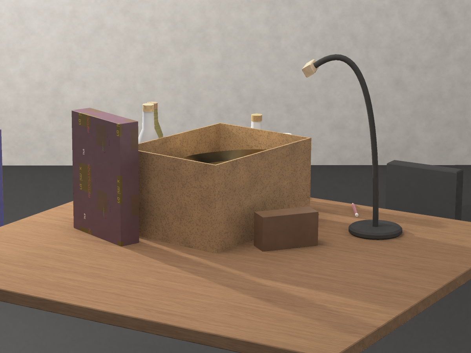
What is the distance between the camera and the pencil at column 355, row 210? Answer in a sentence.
I'd say 4.1 m.
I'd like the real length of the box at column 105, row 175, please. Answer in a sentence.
That's around 0.32 m.
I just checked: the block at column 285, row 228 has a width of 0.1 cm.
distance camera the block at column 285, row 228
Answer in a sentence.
It's about 3.76 m away.
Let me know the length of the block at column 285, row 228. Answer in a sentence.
I'd say 0.16 m.
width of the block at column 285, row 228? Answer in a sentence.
About 0.1 m, going by the photo. Is 0.1 cm a typo?
